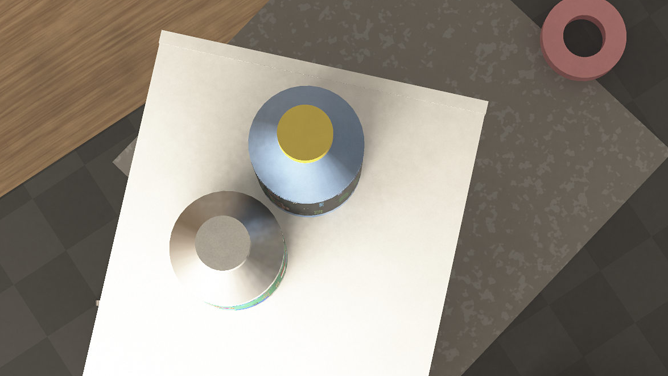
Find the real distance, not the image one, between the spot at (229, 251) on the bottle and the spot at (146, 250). 149 mm
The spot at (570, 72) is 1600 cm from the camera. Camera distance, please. About 1578 mm, going by the photo. Is 1600 cm a typo?
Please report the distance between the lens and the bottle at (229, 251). 1145 mm
